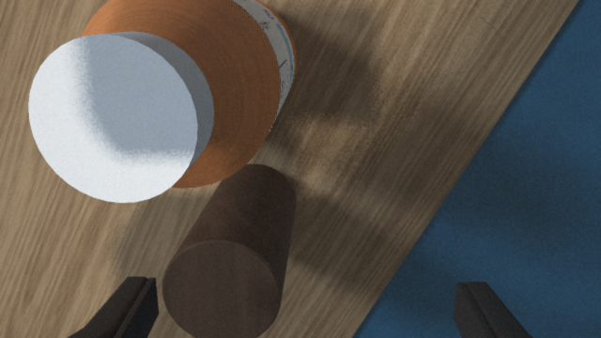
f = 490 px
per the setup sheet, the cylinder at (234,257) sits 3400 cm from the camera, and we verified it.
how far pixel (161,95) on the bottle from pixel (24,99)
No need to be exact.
16 cm

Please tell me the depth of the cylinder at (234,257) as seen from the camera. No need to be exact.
That 3400 cm doesn't fit this picture. I'd estimate 14 cm.

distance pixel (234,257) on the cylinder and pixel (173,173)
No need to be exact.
6 cm

